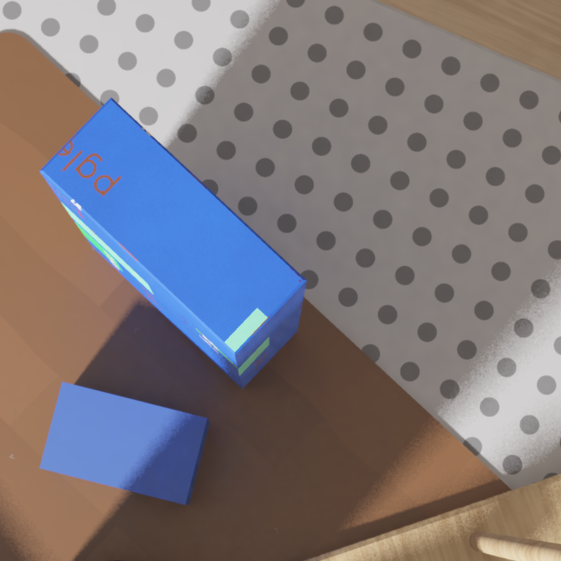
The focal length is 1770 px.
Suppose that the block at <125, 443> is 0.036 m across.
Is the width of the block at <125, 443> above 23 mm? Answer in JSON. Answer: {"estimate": true}
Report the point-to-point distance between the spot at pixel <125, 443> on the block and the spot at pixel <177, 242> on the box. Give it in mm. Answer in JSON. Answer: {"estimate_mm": 161}
